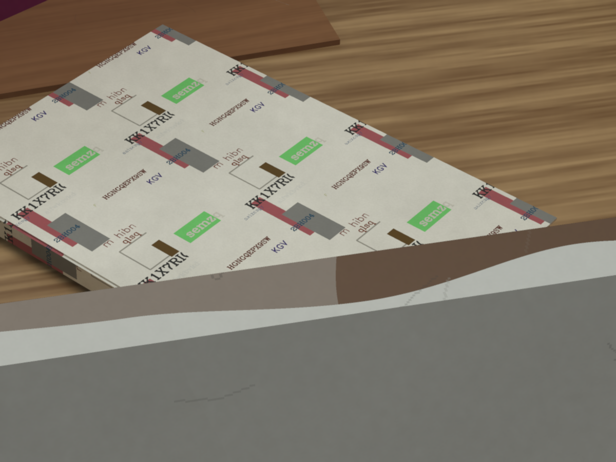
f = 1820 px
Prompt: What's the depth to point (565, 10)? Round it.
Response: 35 inches.

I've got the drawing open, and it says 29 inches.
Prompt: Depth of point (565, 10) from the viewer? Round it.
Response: 29 inches.

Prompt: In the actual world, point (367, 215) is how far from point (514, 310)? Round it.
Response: 10 inches.

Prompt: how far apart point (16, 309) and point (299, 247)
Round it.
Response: 10 inches.

